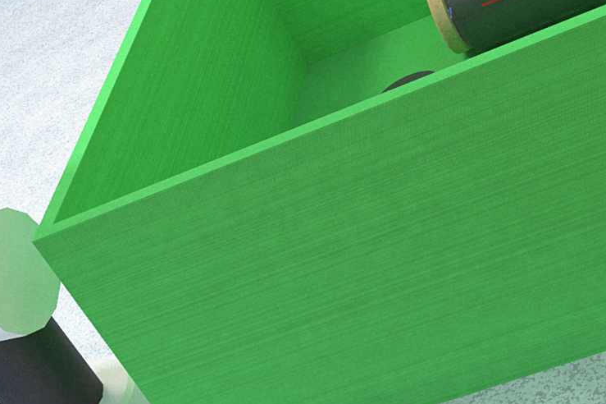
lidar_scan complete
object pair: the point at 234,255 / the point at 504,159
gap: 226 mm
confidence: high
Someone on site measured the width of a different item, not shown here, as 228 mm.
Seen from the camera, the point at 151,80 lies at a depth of 1416 mm.
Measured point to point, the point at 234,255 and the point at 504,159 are 226 mm apart.
